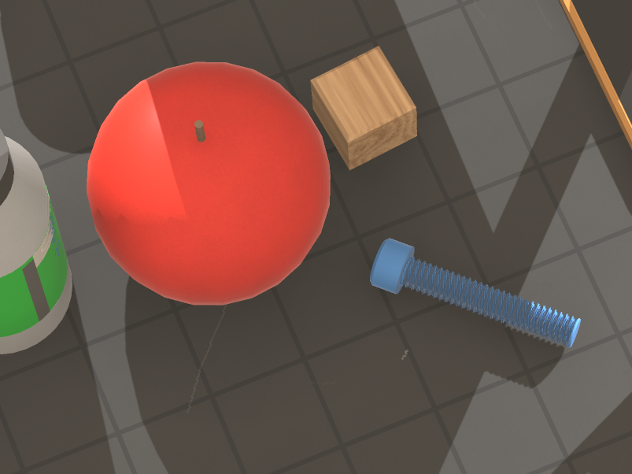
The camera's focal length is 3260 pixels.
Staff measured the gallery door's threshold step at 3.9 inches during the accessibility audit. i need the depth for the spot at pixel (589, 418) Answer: 39 inches.
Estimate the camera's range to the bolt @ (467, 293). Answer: 39.2 inches.
